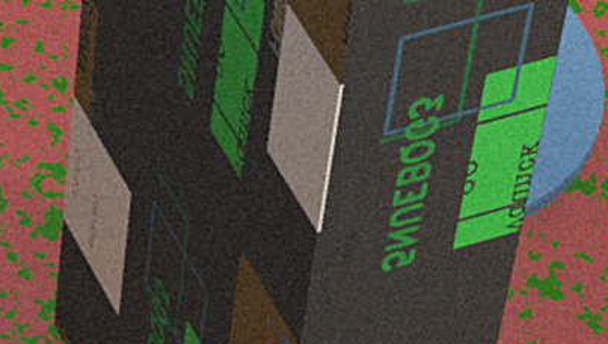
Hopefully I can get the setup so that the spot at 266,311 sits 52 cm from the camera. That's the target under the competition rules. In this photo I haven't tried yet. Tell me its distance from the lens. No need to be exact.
65 cm
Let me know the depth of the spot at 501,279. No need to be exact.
65 cm
